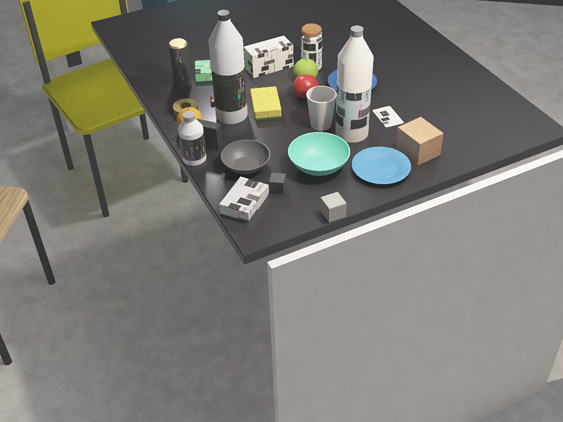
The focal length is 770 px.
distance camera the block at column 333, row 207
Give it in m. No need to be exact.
About 1.8 m
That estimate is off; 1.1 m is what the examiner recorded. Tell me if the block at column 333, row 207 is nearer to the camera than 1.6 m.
Yes
